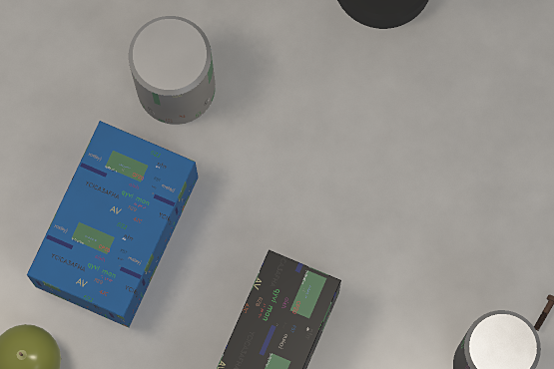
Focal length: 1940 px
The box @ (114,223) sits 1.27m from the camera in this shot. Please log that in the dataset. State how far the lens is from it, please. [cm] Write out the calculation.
Distance ≈ 127.0 cm (as stated)
Answer: 127.0 cm
